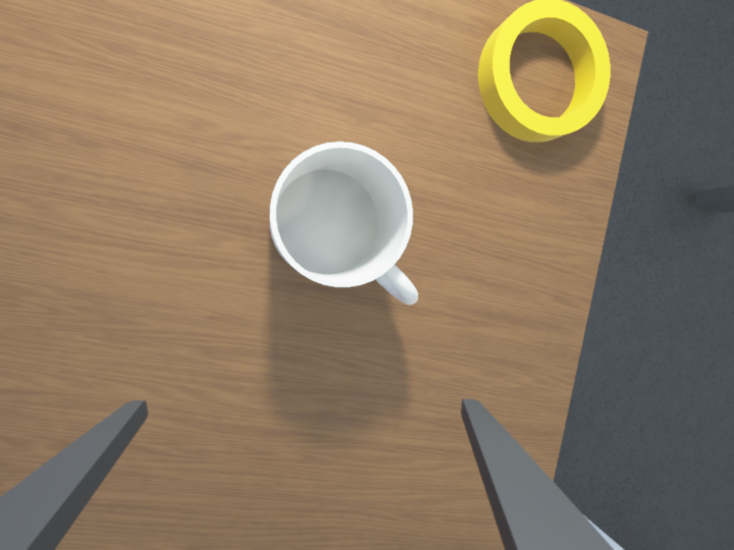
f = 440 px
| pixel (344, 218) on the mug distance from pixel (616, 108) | 260 millimeters |
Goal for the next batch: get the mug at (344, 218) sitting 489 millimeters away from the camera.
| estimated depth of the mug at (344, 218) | 335 millimeters |
